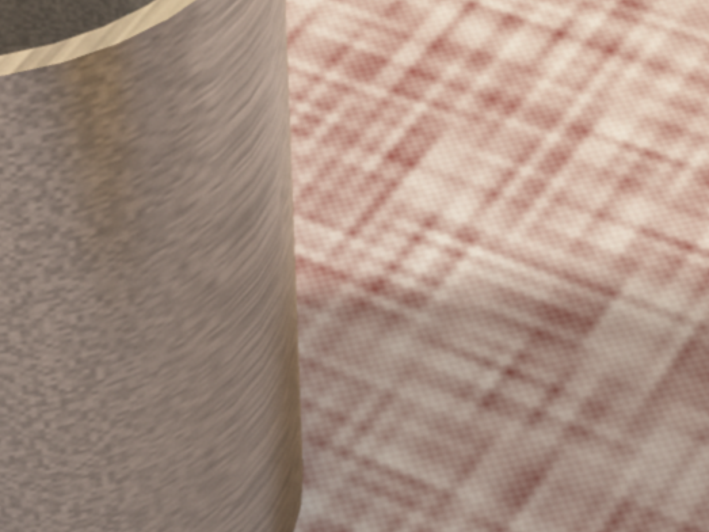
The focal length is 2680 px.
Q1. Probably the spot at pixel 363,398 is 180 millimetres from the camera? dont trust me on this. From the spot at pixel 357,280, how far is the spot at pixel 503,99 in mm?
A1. 43 millimetres

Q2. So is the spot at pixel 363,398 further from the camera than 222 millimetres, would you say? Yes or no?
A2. Yes

